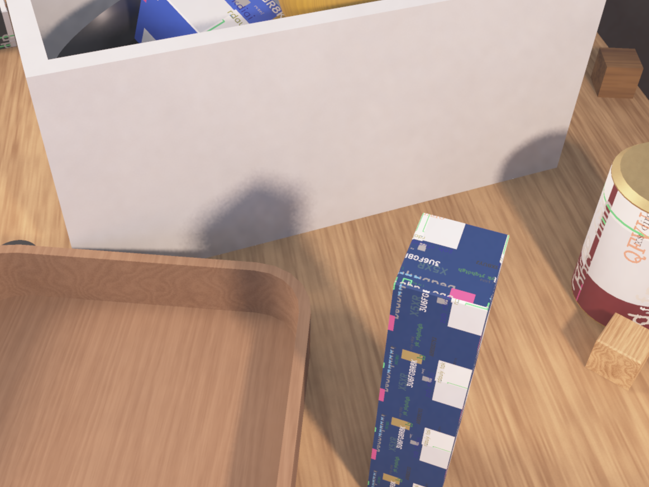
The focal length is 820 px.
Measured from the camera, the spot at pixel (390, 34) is 0.512 metres away.
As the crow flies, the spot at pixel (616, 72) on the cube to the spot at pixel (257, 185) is 0.36 metres.
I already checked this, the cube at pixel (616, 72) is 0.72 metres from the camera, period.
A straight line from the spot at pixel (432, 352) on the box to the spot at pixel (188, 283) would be 0.222 metres long.
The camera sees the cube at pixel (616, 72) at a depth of 0.72 metres.
